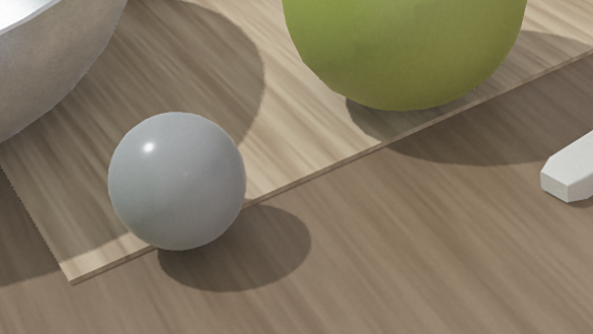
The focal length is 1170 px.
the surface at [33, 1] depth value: 19 inches
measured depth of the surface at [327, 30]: 14 inches
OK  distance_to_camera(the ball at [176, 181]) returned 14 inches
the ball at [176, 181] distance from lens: 14 inches
